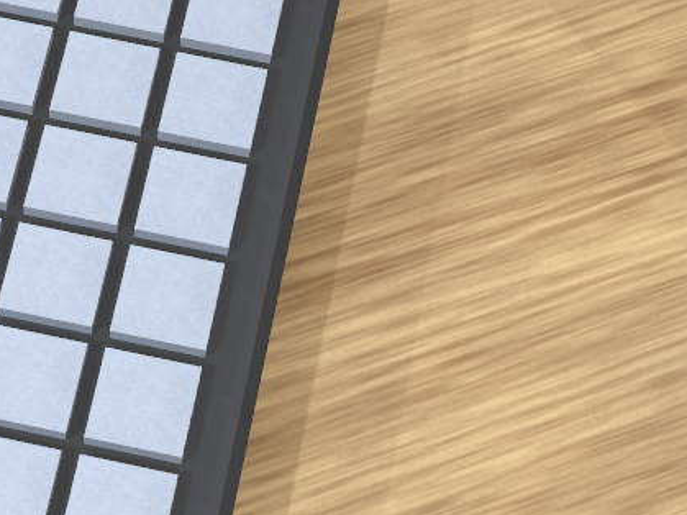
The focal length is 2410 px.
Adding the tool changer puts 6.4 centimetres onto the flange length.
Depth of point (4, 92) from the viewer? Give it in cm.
40.9 centimetres
